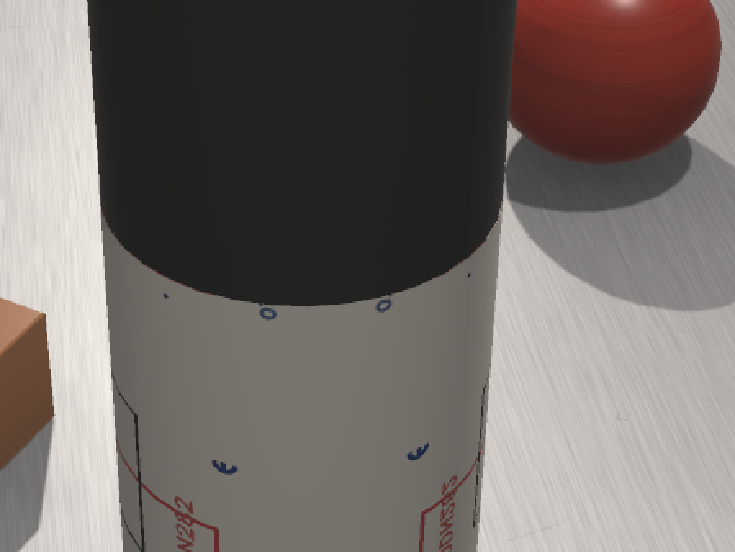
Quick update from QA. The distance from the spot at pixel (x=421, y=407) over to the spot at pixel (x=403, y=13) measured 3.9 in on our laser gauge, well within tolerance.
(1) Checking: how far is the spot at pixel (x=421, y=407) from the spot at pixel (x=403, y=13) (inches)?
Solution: 3.9 in
